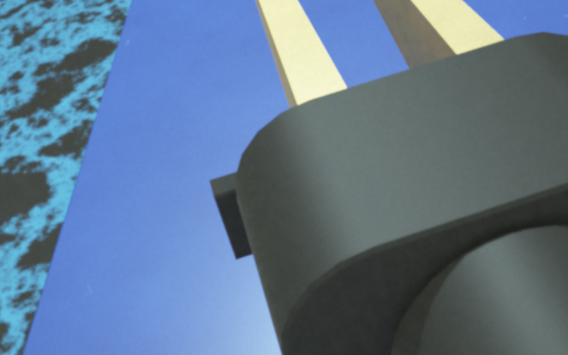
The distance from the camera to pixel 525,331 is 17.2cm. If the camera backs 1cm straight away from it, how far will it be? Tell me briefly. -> That would be 18.2cm.
